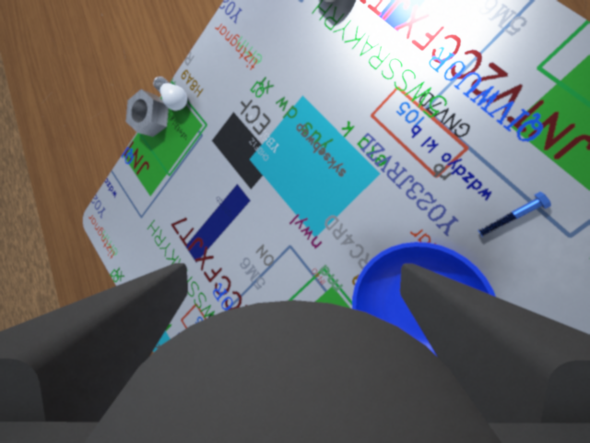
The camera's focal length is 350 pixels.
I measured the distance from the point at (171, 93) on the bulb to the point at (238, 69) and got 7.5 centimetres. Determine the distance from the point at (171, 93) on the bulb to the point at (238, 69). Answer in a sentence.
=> The Euclidean distance from the point at (171, 93) on the bulb to the point at (238, 69) measures 7.5 centimetres.
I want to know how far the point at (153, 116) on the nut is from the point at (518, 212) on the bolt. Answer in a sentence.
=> Taking depth into account, the point at (153, 116) on the nut and the point at (518, 212) on the bolt are 35.4 centimetres apart.
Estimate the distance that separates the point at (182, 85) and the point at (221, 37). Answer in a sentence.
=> The straight-line distance between the point at (182, 85) and the point at (221, 37) is 6.8 centimetres.
